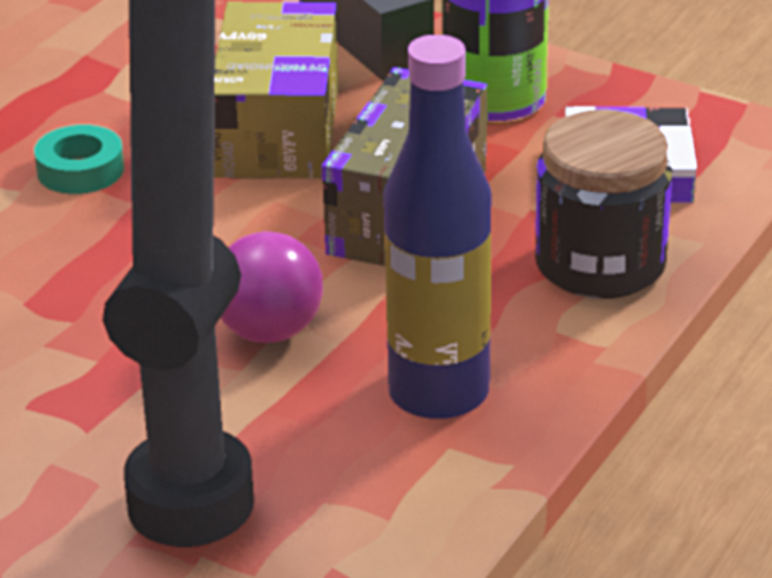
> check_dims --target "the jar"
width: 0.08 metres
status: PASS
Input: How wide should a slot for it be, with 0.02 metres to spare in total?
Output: 0.1 metres
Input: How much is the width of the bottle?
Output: about 0.06 metres
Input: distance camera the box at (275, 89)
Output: about 1.44 metres
